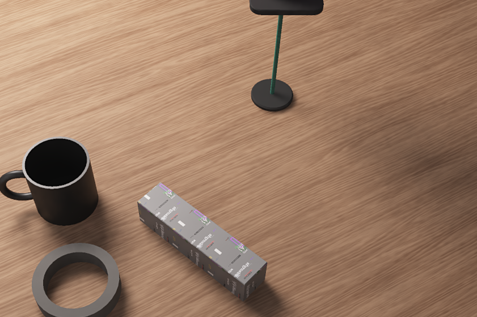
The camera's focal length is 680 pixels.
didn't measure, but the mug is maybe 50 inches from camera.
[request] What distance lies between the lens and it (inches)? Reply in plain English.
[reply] Its depth is about 35.3 inches.
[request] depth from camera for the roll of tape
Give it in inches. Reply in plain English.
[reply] Looks like 32.7 inches.
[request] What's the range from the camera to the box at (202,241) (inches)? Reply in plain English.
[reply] Maybe 32.1 inches.
